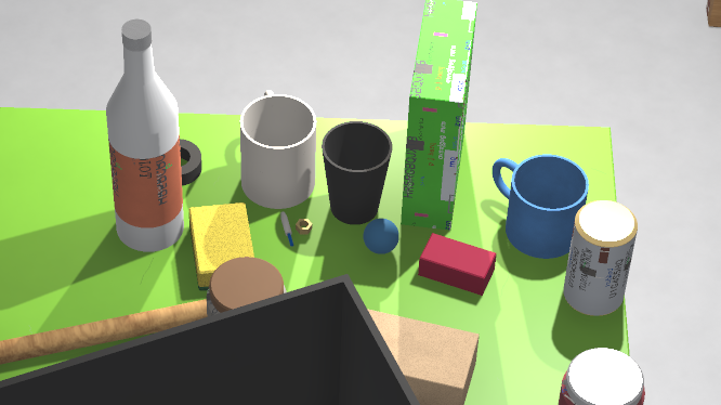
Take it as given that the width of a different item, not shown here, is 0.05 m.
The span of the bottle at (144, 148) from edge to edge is 0.07 m.
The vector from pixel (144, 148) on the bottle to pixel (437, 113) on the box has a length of 0.31 m.
